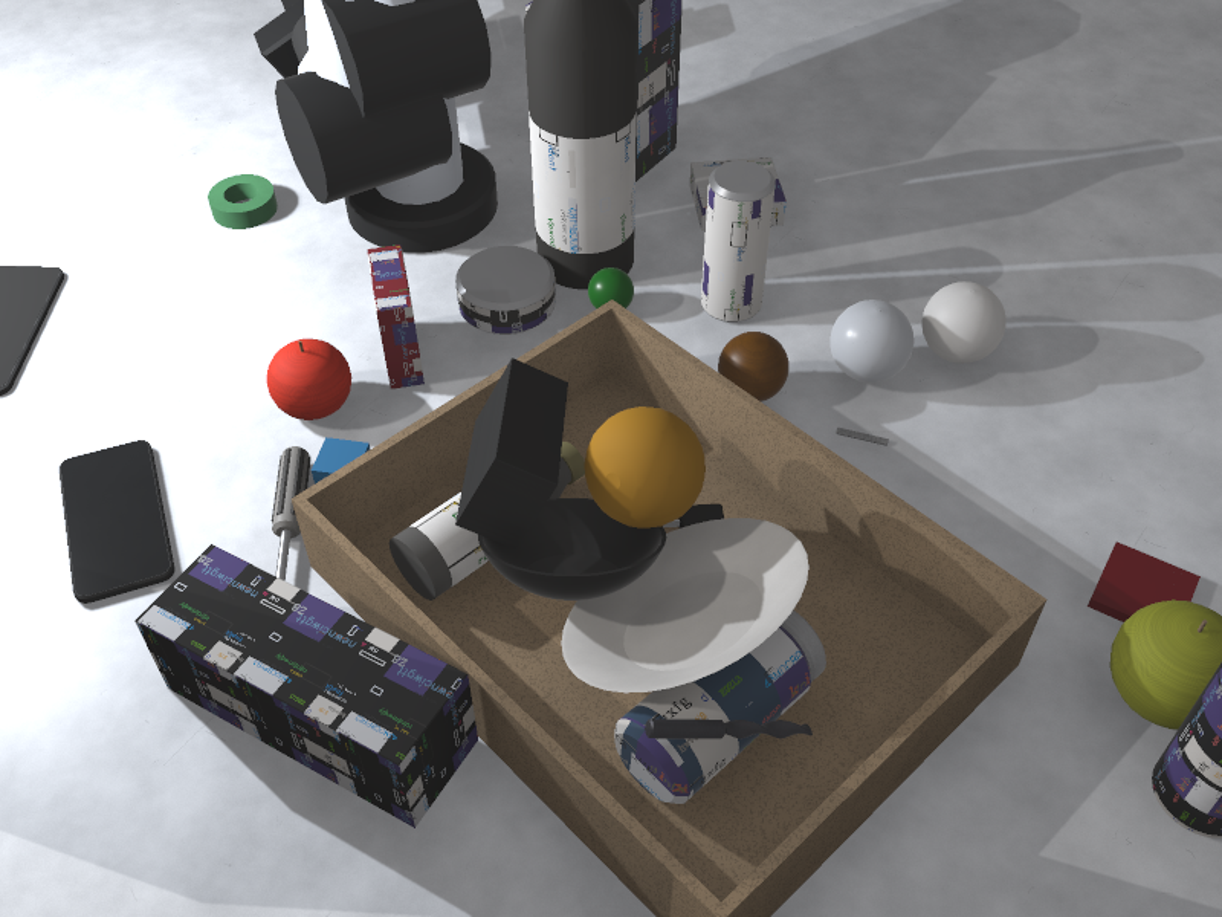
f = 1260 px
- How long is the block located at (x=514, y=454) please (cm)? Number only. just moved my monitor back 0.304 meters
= 12.6
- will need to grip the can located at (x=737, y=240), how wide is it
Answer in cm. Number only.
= 5
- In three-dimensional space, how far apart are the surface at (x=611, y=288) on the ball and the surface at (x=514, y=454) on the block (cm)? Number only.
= 30.8
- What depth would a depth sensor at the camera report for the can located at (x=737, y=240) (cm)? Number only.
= 101.4
